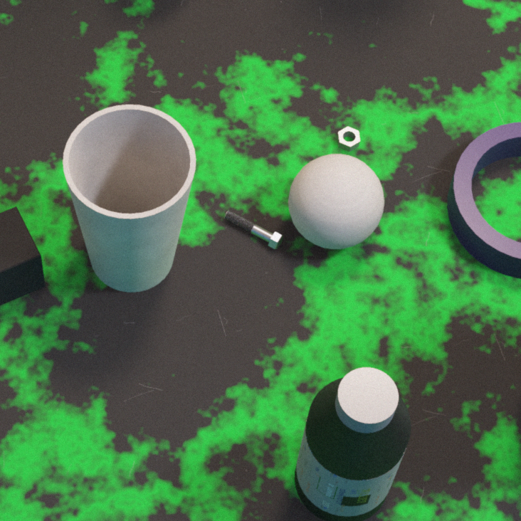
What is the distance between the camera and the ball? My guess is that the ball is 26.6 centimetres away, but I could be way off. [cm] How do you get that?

True span ≈ 5.5 cm
Endpoints: (302, 235), (369, 168)
Span in the image = √((369 − 302)² + (235 − 168)²) = 95 px
Focal length ≈ 1580 px
Distance = focal length × true span / span in the image = 1580 × 5.5 / 95 = 91.5 cm
